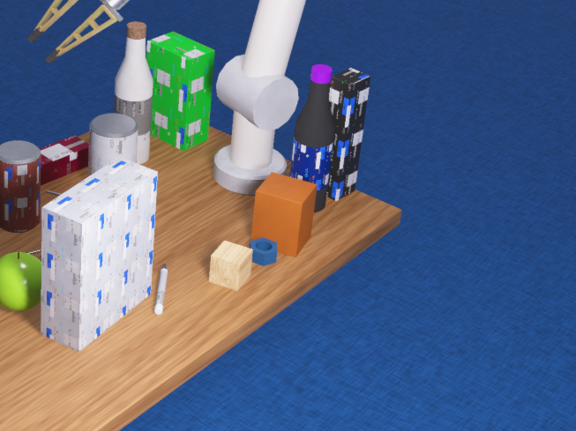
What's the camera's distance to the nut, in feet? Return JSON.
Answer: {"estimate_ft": 6}
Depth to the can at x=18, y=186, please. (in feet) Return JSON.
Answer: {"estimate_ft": 6}
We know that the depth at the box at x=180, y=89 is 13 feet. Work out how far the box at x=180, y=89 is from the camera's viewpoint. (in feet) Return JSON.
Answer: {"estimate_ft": 13}
